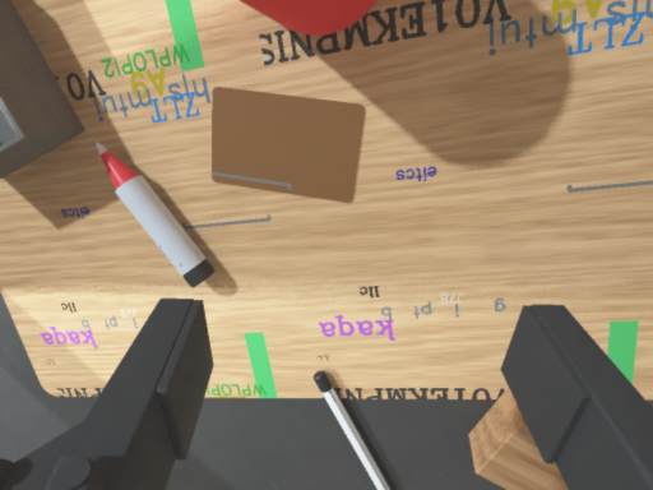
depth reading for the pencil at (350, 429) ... 28 centimeters
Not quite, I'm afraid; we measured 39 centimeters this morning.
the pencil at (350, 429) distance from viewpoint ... 39 centimeters
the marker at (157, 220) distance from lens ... 34 centimeters
